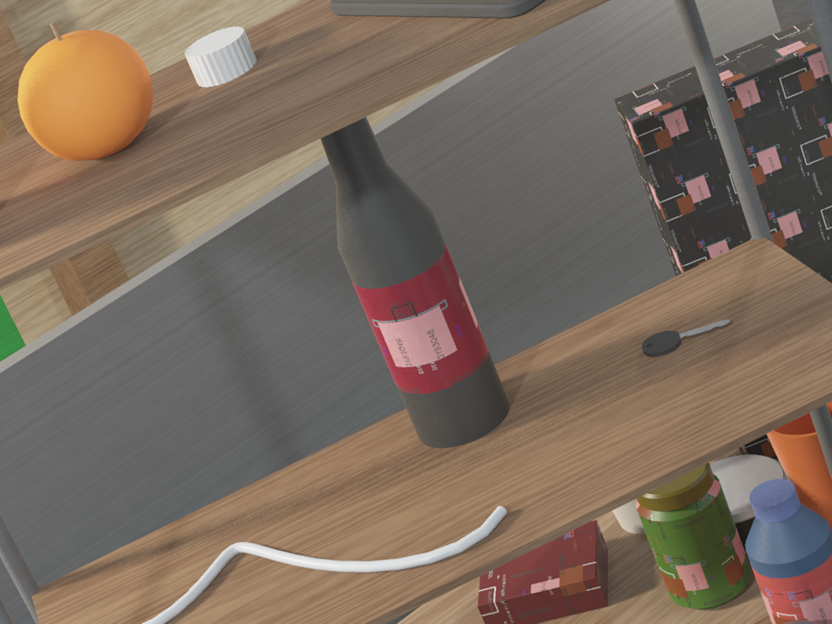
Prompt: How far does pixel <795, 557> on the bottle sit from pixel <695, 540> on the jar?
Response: 11.6 centimetres.

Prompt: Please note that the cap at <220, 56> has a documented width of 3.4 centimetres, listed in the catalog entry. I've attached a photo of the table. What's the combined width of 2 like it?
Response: 6.8 centimetres.

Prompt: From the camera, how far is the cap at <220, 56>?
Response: 113.3 centimetres.

